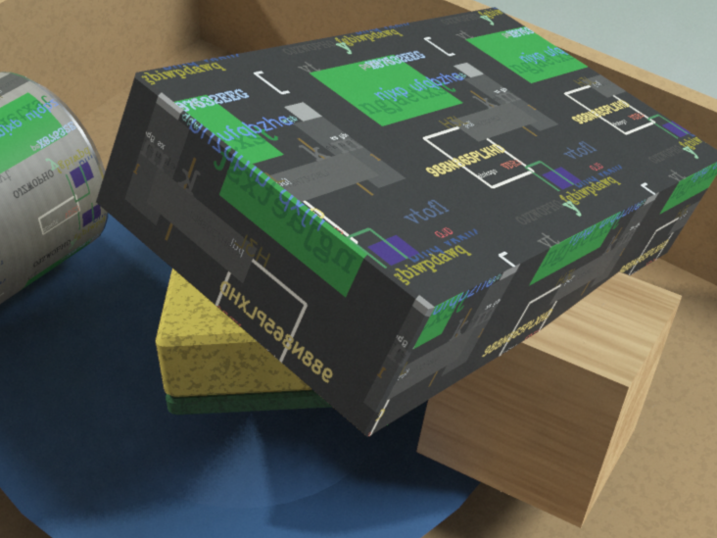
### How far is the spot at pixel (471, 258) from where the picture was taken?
276 mm

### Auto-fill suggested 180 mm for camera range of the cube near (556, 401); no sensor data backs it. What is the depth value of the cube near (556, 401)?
335 mm

